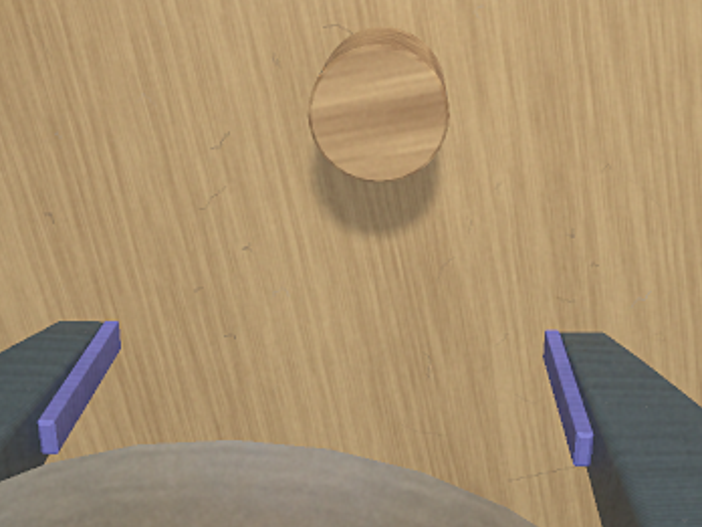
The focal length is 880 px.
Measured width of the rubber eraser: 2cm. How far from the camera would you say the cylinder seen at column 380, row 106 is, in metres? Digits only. 0.235
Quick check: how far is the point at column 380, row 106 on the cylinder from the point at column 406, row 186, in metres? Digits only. 0.051
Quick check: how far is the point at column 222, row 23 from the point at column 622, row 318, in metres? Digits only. 0.161
